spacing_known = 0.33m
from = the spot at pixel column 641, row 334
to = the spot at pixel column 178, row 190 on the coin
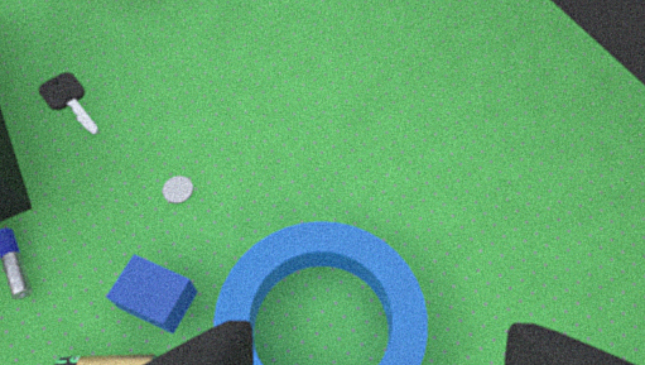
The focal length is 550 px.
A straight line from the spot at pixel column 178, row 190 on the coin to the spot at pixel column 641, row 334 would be 0.33m long.
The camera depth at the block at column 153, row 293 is 0.34m.
